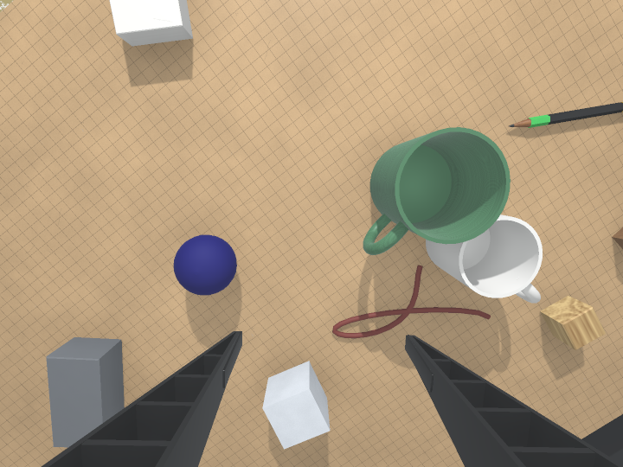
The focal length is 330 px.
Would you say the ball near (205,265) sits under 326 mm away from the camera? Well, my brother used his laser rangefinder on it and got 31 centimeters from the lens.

yes

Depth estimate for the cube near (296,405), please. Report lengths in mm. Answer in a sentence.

Measured from the camera, the cube near (296,405) is 342 mm away.

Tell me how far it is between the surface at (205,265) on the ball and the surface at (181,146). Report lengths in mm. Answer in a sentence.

A string stretched from the surface at (205,265) on the ball to the surface at (181,146) would measure 132 mm.

